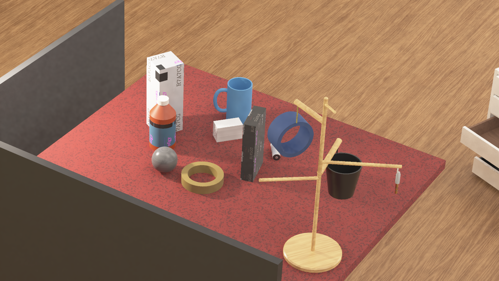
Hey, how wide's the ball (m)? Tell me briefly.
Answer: I'd say 0.07 metres.
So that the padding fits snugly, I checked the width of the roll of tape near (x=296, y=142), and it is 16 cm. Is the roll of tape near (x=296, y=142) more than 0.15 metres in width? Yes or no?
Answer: yes
